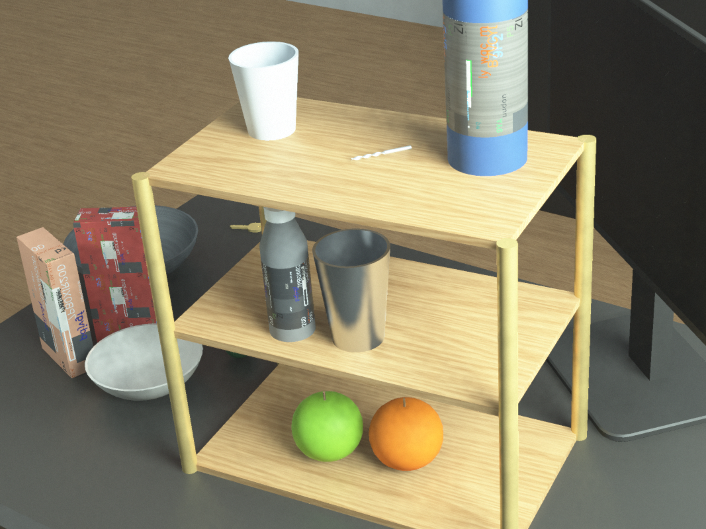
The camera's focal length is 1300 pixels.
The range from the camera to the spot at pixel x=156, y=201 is 3.95 meters.
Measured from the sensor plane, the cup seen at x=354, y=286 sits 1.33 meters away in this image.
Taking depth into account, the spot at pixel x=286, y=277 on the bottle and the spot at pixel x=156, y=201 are 2.94 meters apart.
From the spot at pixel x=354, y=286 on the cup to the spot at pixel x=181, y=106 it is 3.67 meters.
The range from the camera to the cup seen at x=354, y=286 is 1.33 meters.
